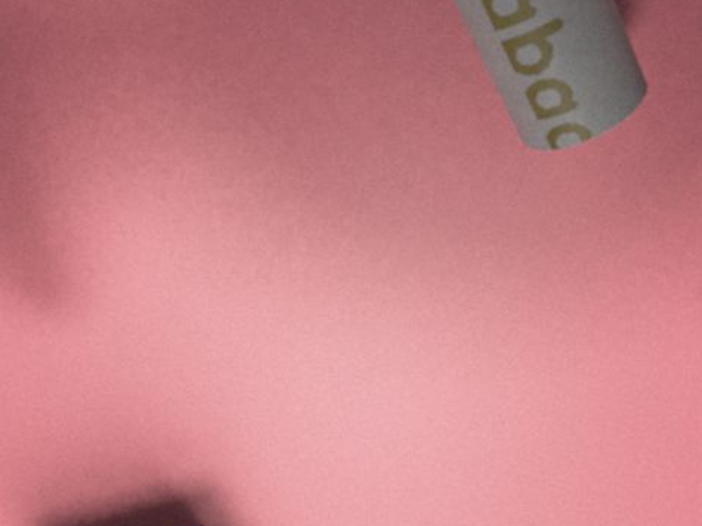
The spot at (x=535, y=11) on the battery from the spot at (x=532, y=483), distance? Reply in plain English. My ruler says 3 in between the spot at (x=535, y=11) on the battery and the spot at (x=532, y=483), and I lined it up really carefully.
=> Straight-line distance, the spot at (x=535, y=11) on the battery to the spot at (x=532, y=483): 3 in.
